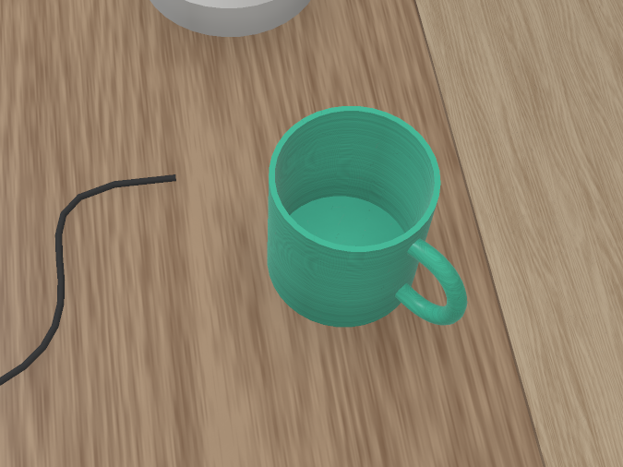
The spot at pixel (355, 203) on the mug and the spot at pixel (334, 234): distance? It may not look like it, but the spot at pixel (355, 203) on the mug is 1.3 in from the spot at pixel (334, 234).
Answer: 1.3 in
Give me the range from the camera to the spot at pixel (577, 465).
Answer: 71.9 in
